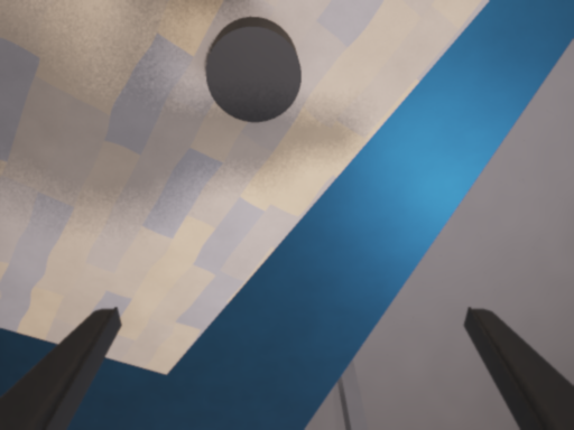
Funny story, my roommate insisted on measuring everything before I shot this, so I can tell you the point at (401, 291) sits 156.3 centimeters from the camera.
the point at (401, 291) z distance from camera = 156.3 centimeters
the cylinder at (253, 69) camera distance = 22.6 centimeters
